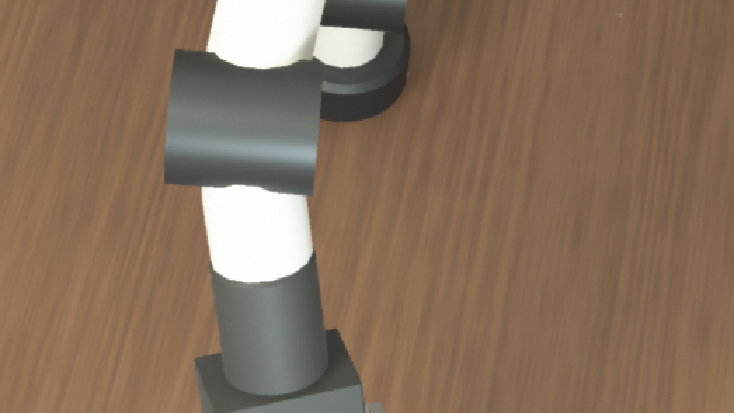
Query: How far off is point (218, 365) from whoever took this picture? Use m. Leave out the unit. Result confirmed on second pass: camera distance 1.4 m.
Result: 1.4
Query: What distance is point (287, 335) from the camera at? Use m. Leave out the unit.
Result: 1.36
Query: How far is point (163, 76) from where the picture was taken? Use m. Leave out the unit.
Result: 1.77
